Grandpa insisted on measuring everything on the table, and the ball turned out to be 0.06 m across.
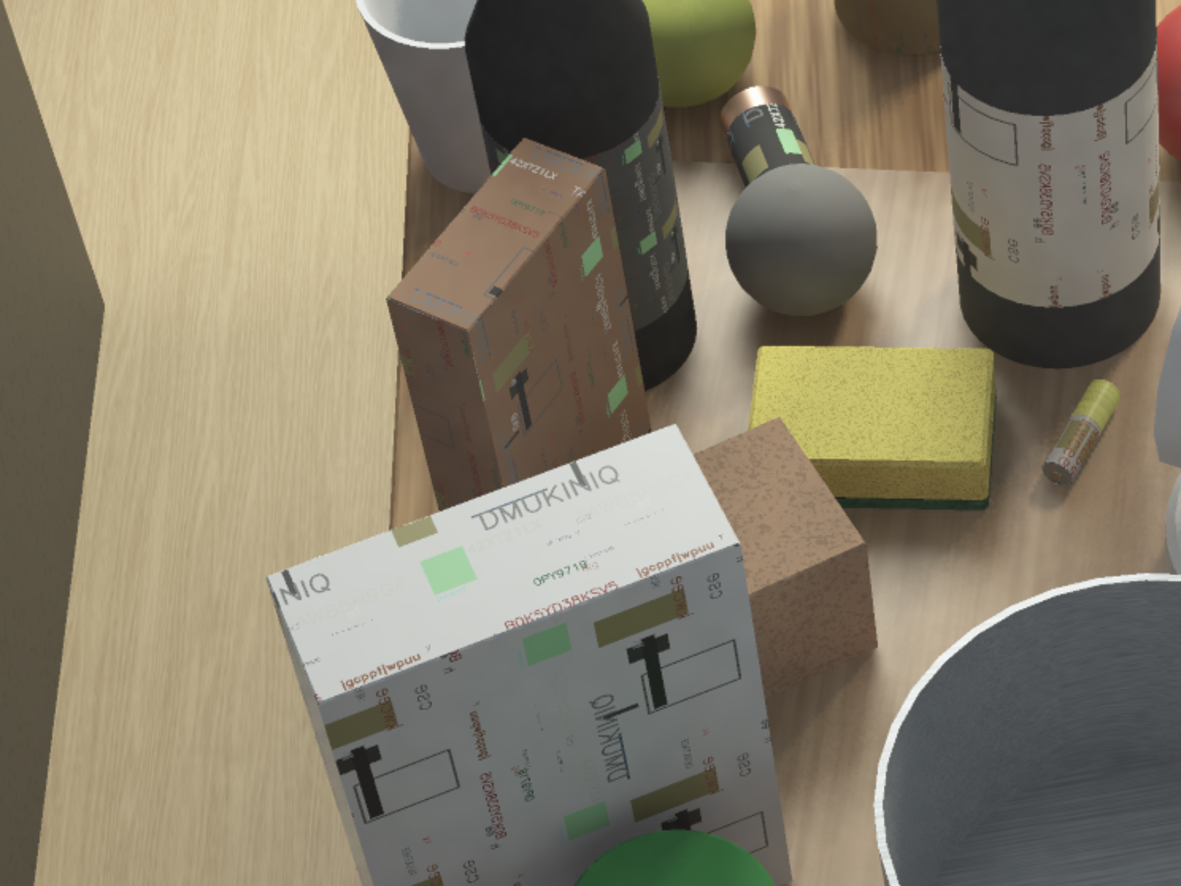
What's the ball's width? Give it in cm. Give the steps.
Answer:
Physical size = 6.0 cm (given)
Answer: 6.0 cm
